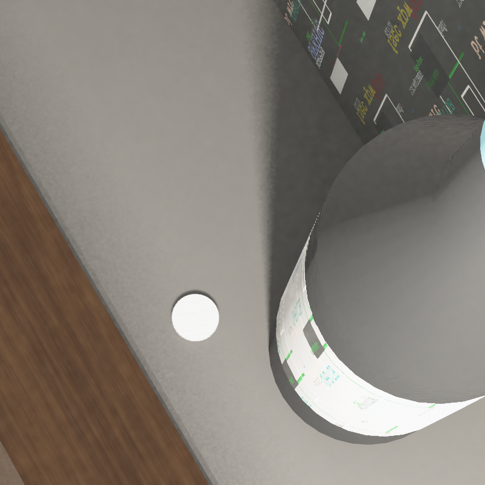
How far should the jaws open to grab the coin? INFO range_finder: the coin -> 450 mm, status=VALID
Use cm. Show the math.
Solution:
Depth ≈ 45.0 cm (from the question)
Edge pixels: (171, 317), (219, 317)
Span in pixels = 219 - 171 = 48 px
Focal length ≈ 1450 px
Actual span = depth · span in pixels / focal length = 45.0 · 48 / 1450 = 1.5 cm
